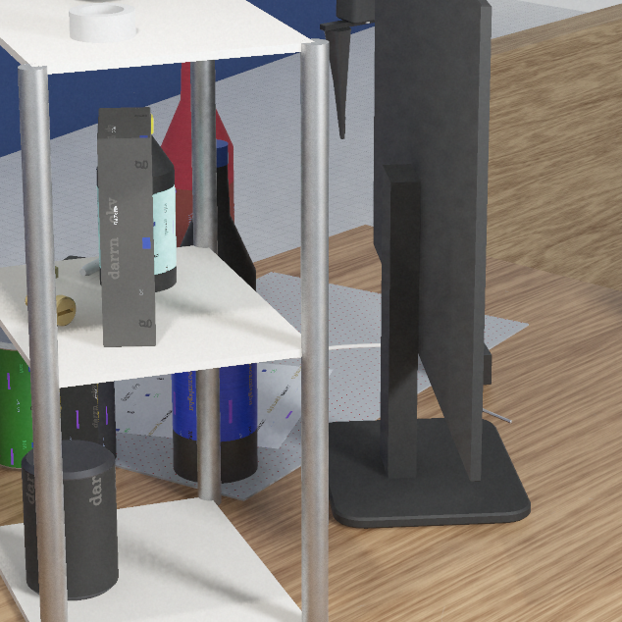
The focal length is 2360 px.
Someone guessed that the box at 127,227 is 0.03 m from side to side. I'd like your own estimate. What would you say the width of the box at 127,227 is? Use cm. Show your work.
Distance ≈ 171.4 cm
Edge pixels: (100, 227), (152, 226)
Apparent size = sqrt((152 - 100)^2 + (227 - 226)^2) = 52 px
Physical size = distance * apparent size / focal length = 171.4 * 52 / 2360 = 3.8 cm
